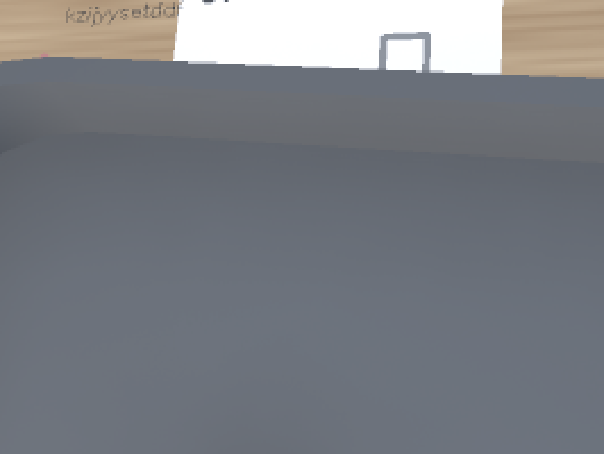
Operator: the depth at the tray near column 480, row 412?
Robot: Around 21.6 cm.
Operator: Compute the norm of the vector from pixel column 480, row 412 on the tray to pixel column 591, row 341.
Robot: Around 2.8 cm.
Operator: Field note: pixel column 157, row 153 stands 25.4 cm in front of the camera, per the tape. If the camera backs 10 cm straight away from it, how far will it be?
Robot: 35.4 cm.
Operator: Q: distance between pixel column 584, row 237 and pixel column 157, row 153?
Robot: Around 10.4 cm.
